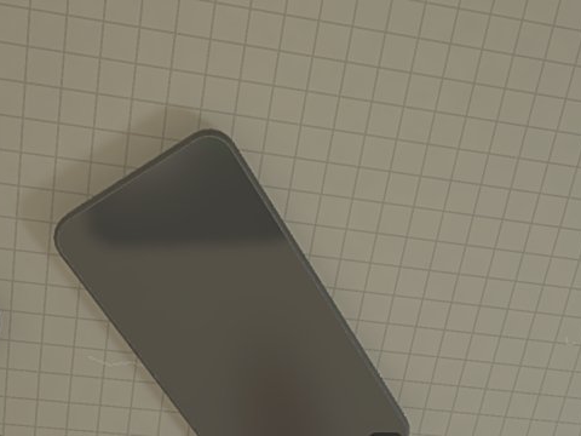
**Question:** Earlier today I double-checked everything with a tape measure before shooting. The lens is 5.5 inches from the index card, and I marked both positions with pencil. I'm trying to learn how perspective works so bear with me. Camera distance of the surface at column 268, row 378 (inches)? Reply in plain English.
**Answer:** Looks like 8.5 inches.

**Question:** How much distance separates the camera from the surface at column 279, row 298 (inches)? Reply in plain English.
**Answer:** The camera is 8.2 inches from the surface at column 279, row 298.

